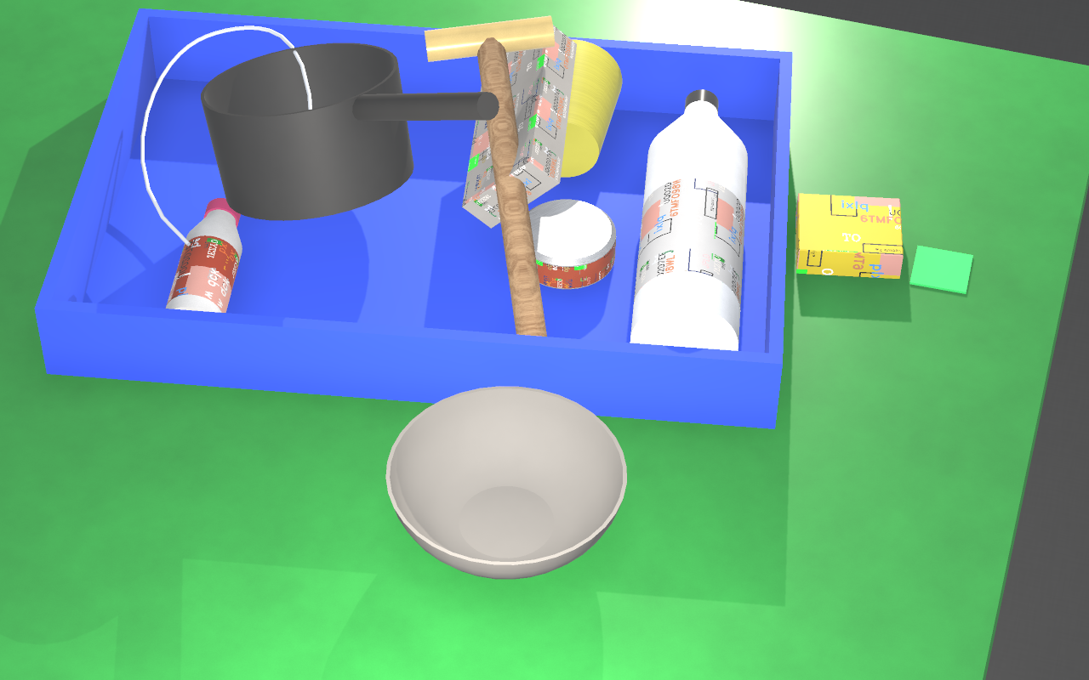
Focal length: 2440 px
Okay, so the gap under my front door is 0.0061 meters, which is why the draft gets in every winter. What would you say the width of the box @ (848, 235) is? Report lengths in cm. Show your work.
Depth ≈ 210.1 cm
Opposite edges: (795, 233), (901, 238)
Size in pixels = √((901 - 795)² + (238 - 233)²) = 106 px
Physical size = depth · size in pixels / focal length = 210.1 · 106 / 2440 = 9.1 cm
